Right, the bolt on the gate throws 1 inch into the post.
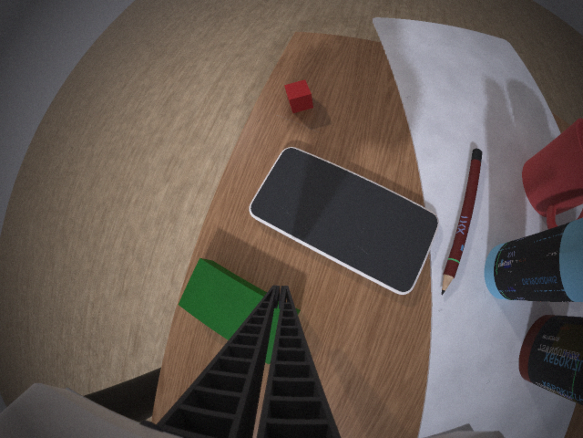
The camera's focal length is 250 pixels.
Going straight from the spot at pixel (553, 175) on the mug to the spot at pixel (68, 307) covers 88 inches.
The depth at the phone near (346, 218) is 7 inches.
